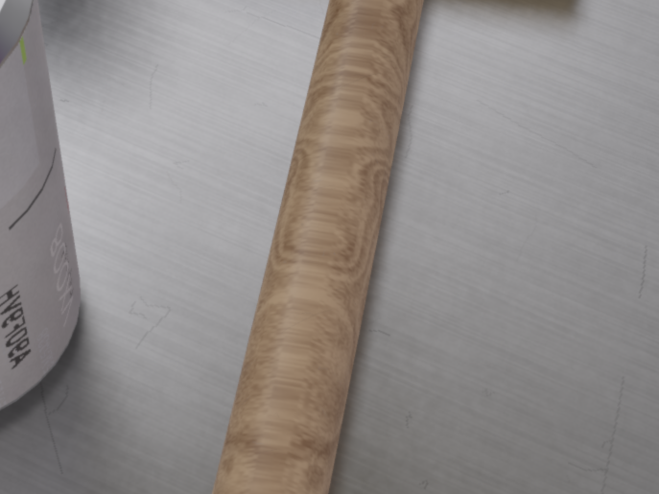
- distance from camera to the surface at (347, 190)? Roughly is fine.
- 44 centimetres
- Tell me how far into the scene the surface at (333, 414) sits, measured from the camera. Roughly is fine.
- 40 centimetres
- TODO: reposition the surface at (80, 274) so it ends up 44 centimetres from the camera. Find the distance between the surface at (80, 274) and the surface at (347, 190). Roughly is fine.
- 7 centimetres
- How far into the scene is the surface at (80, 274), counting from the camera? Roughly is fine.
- 45 centimetres
